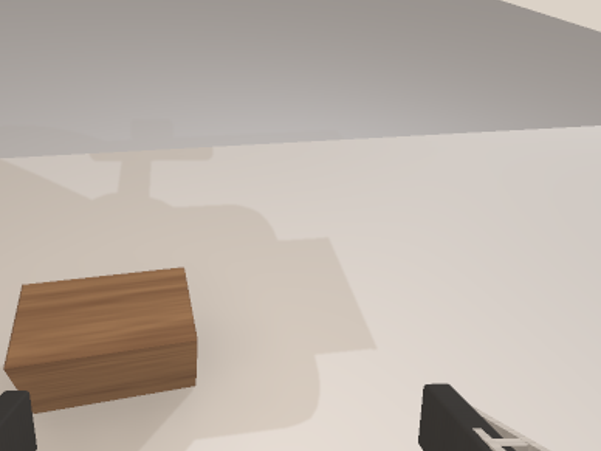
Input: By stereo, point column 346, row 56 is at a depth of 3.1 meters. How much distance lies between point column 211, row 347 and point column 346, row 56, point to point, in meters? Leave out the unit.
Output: 3.258
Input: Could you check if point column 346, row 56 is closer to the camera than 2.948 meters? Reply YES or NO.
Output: NO
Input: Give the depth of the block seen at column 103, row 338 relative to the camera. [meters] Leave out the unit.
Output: 0.115
